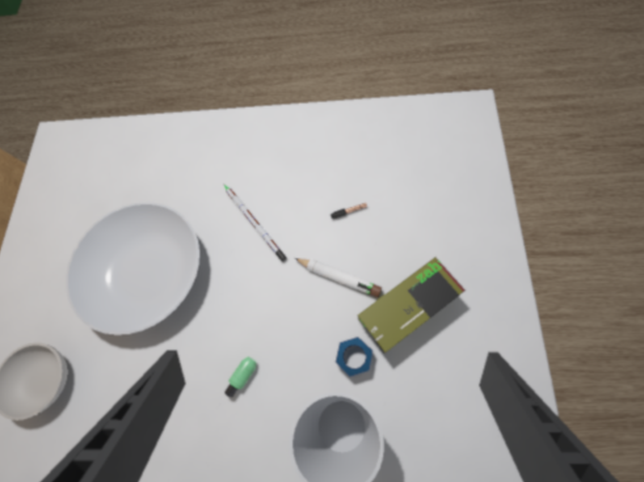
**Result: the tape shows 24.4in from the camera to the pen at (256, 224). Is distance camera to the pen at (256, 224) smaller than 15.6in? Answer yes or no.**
No.

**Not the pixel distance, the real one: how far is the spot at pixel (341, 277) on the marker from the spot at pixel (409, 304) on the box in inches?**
4.8in.

